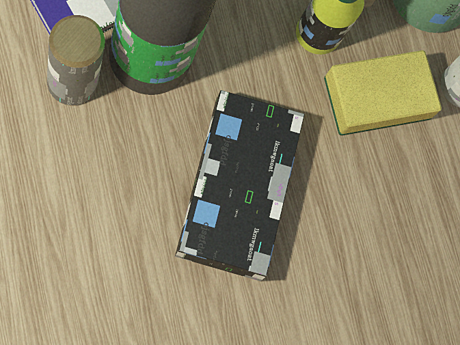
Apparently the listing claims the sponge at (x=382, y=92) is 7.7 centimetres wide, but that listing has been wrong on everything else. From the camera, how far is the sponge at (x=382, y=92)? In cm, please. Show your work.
Actual size ≈ 7.2 cm
Edges: (376, 58), (388, 127)
Size in the image = √((388 - 376)² + (127 - 58)²) = 70 px
Focal length ≈ 1250 px
Distance = focal length · actual size / size in the image = 1250 · 7.2 / 70 = 128.6 cm
